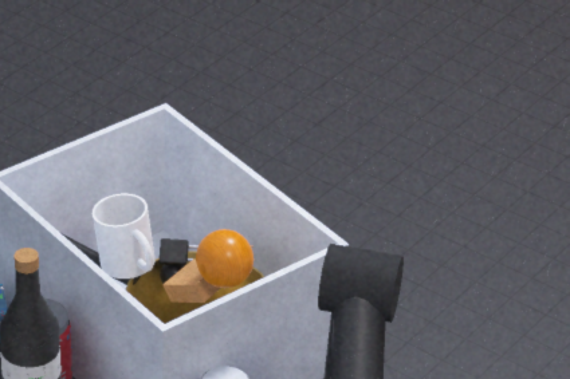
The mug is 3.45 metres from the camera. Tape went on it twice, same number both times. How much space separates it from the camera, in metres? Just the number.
3.45

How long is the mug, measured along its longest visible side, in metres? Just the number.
0.14

